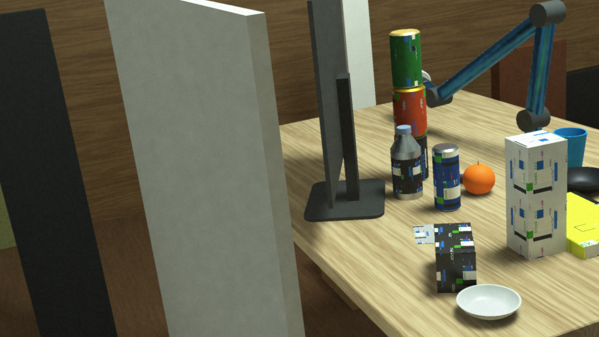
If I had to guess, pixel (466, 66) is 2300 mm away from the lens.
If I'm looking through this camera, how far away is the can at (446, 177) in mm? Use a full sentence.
The depth at the can at (446, 177) is 1415 mm.
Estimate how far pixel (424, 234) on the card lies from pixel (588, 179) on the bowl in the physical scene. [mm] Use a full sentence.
In the real scene, pixel (588, 179) on the bowl and pixel (424, 234) on the card are separated by 415 mm, point to point.
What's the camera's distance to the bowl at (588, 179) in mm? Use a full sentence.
In camera coordinates, the bowl at (588, 179) has a depth of 1503 mm.
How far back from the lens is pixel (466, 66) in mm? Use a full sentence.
The depth of pixel (466, 66) is 1781 mm.
